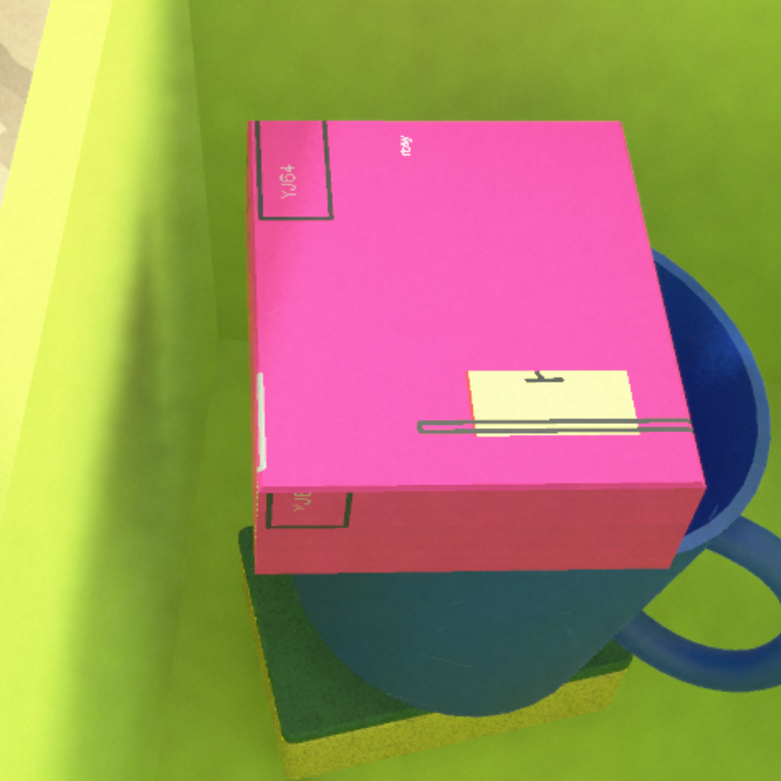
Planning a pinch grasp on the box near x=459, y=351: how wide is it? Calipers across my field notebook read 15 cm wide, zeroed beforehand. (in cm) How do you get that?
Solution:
Depth ≈ 28.6 cm
Opposite edges: (249, 347), (670, 341)
Apparent size = √((670 − 249)² + (347 − 341)²) = 421 px
Focal length ≈ 1560 px
Actual size = depth × apparent size ÷ focal length = 28.6 × 421 ÷ 1560 = 7.7 cm
